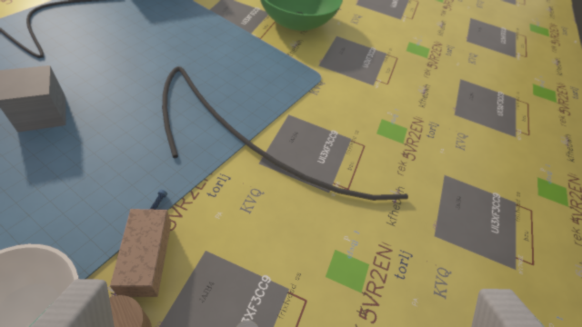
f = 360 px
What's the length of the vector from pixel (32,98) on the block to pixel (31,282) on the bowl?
19 cm
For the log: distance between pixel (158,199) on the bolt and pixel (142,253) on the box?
7 cm
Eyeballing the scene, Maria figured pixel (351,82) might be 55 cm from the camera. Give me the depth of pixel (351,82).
54 cm
